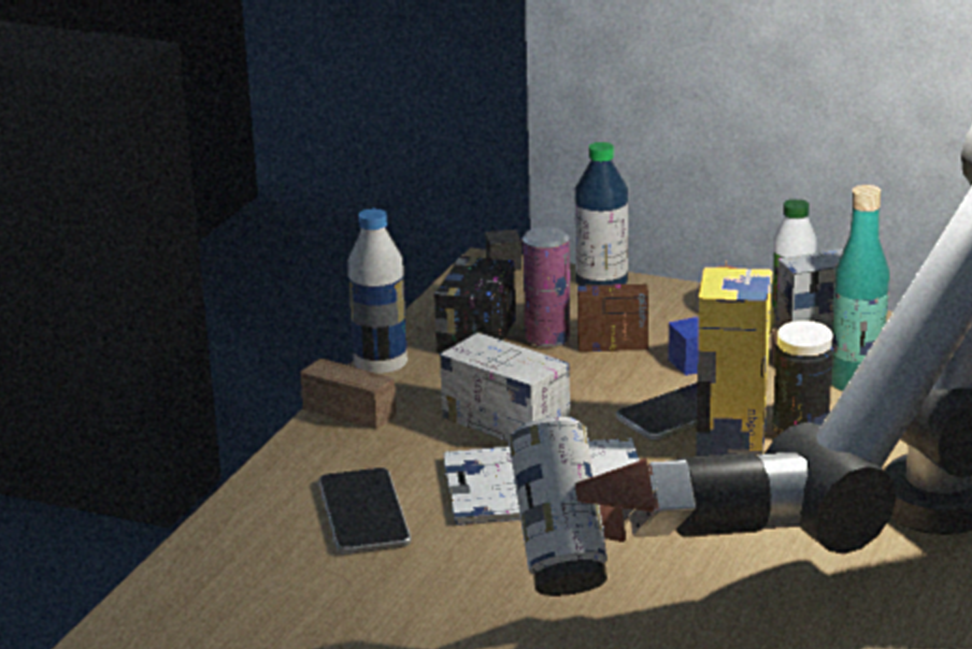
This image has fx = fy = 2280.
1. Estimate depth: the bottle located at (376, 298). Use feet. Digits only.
8.4
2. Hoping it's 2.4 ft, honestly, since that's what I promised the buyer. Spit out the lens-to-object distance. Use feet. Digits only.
8.4
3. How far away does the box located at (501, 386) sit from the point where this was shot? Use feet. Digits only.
7.9
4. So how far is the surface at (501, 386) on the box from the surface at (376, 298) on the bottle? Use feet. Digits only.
0.7
